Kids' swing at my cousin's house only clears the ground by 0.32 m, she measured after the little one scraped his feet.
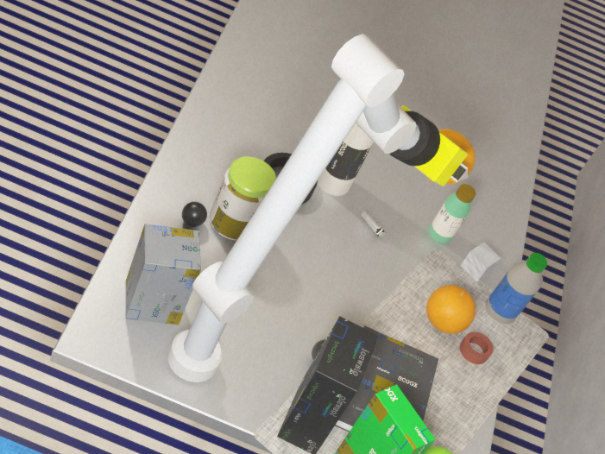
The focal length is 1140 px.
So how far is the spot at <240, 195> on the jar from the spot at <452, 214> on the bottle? 0.38 m
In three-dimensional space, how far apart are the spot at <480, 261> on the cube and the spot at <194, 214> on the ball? 0.48 m
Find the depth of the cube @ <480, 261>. 1.88 m
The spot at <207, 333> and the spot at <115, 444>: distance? 0.76 m
